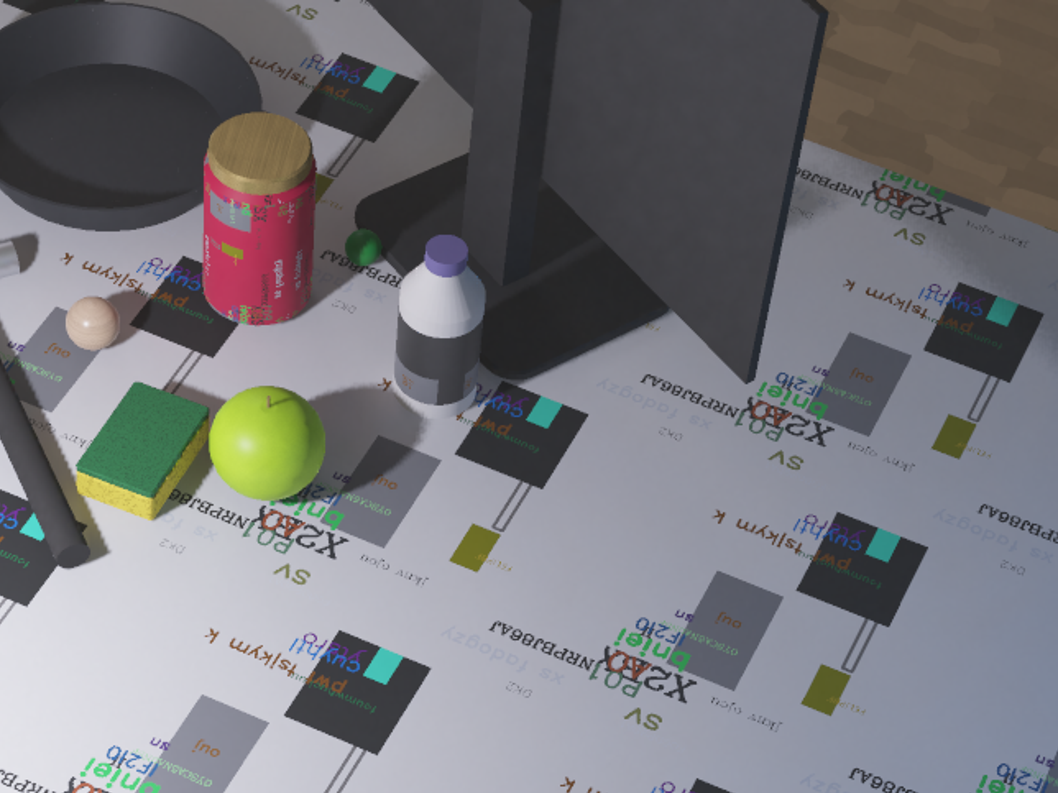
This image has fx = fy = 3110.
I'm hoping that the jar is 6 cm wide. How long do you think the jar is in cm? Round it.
16 cm.

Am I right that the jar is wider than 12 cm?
Nope.

